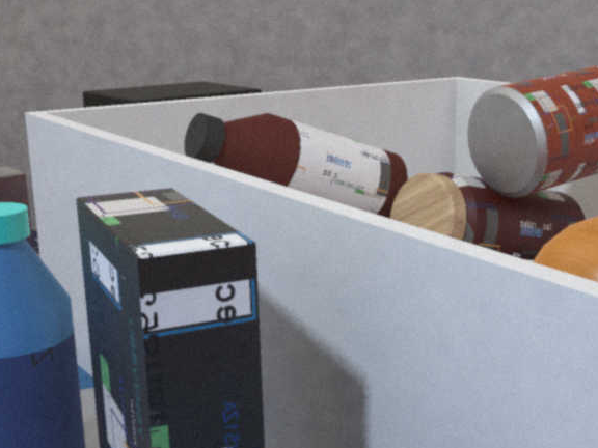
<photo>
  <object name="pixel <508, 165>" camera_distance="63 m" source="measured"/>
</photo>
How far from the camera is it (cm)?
Roughly 63 centimeters. The 63 m figure must have the wrong number or unit.
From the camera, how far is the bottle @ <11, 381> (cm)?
46 centimeters
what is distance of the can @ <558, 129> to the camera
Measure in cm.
61 centimeters
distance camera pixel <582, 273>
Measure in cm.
37 centimeters
